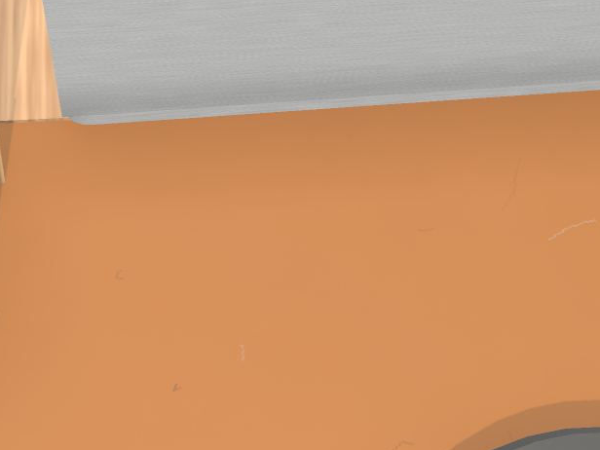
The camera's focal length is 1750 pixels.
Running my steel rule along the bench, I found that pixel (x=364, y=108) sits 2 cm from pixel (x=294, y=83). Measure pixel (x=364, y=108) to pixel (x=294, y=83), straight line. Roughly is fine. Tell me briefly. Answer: 2 cm, going by the figure you gave.
